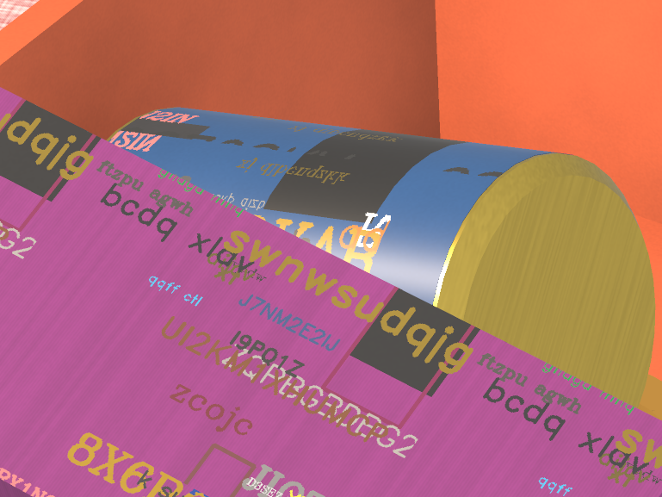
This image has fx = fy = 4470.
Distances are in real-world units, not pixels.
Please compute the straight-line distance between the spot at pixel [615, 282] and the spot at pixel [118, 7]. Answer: 13.1 centimeters.
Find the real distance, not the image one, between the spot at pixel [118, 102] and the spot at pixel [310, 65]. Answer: 7.8 centimeters.
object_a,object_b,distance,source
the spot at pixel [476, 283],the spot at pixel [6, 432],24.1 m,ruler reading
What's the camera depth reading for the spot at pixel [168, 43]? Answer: 98.3 centimeters.
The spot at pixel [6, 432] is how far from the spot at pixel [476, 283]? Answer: It looks closer to 24.1 centimeters, so I'd double-check that 24.1 m.
